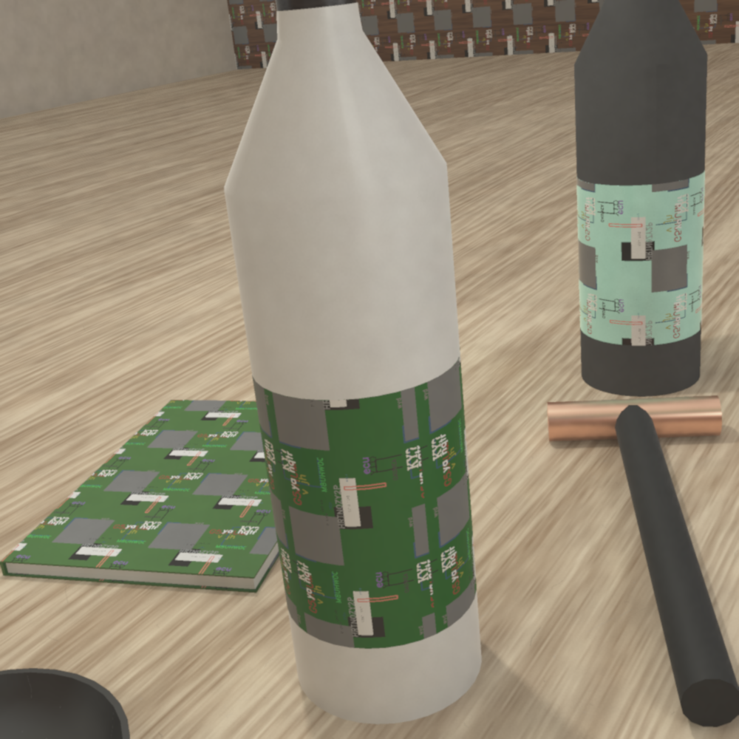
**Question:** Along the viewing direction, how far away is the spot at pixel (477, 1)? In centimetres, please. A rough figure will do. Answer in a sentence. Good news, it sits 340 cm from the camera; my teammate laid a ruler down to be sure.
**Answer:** No need to estimate: it's 340 cm.

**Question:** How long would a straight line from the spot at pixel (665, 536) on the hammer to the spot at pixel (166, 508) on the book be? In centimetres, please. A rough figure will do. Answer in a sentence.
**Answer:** I get 29 cm.

